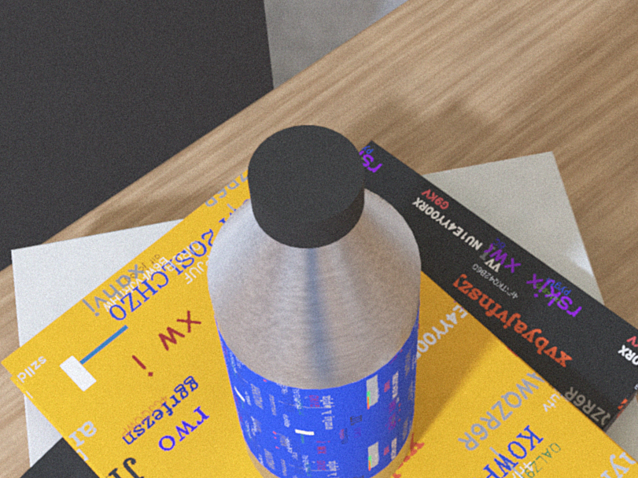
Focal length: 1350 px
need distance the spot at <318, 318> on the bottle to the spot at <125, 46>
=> around 82.8cm
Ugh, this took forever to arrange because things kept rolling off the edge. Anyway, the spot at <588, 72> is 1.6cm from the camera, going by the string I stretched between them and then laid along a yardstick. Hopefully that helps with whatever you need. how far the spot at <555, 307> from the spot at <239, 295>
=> around 19.1cm
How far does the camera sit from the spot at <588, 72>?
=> About 65.9cm, going by the photo. Is 1.6cm a typo?
